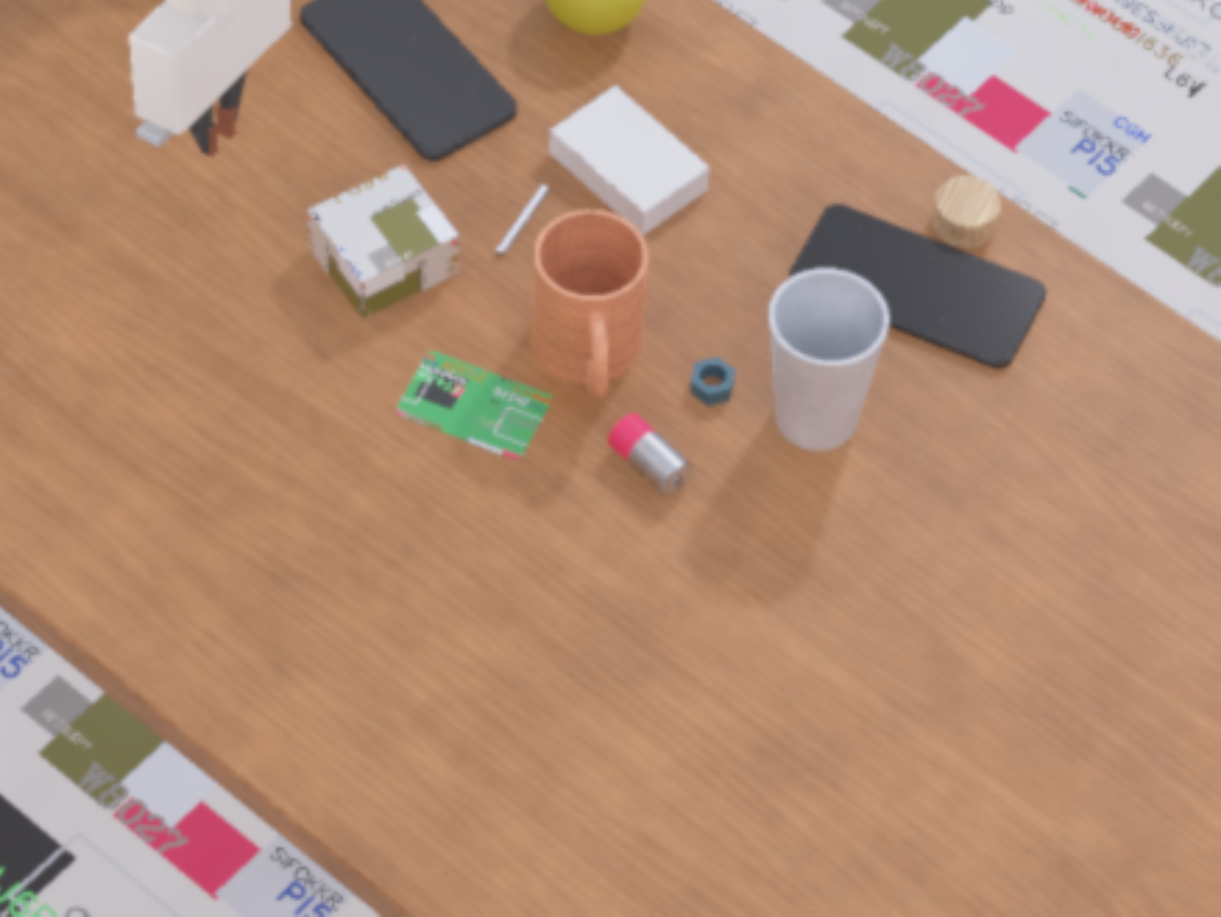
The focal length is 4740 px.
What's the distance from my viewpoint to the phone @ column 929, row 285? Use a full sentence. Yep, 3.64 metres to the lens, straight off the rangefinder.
The scene depth at the phone @ column 929, row 285 is 3.64 metres.
